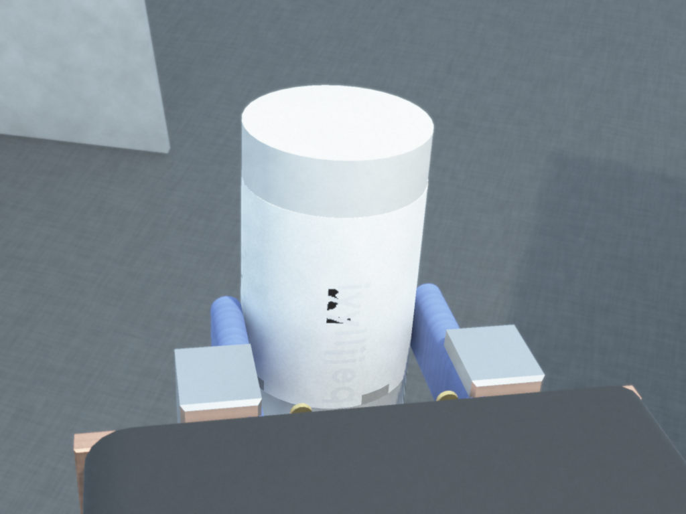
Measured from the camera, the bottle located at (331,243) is 23.8 centimeters away.
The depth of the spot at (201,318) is 140.2 centimeters.
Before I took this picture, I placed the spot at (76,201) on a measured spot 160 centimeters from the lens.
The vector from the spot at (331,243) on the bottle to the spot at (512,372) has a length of 5.4 centimeters.
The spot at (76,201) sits 160 centimeters from the camera.
